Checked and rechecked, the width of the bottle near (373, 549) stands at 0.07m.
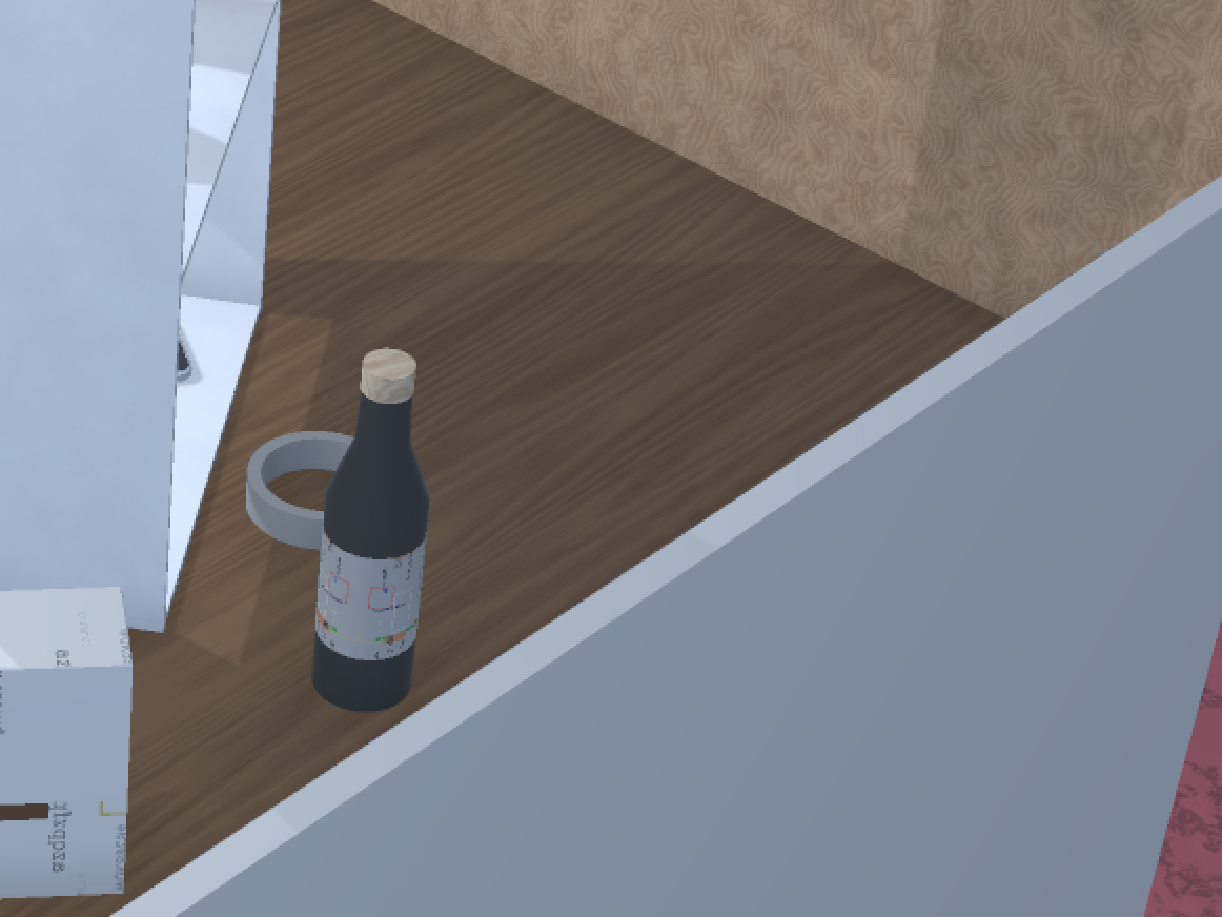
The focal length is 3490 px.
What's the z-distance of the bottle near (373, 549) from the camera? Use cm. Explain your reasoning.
Actual size: about 7.0 cm (from the question)
Edge pixels: (325, 526), (425, 534)
Apparent size = sqrt((425 - 325)^2 + (534 - 526)^2) = 100 px
Depth = focal length * actual size / apparent size = 3490 * 7.0 / 100 = 244.3 cm
